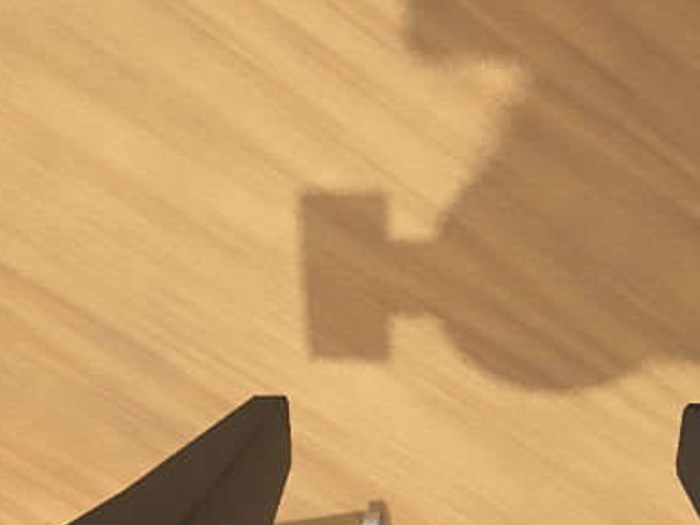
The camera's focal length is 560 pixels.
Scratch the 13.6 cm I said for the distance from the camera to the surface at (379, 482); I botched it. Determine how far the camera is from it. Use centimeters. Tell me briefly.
15.8 cm from the camera.
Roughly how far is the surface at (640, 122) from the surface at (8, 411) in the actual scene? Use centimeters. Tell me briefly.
They're about 18.2 cm apart.
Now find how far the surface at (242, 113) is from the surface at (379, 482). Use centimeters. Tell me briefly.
I get 10.5 cm.
